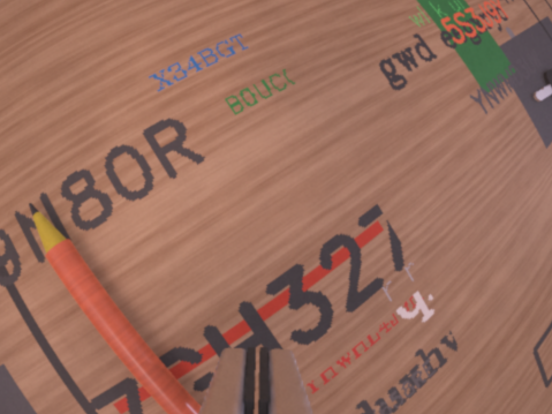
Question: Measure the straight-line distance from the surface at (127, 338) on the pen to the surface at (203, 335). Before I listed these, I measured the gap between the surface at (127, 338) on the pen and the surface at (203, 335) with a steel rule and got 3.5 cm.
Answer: 3.5 cm

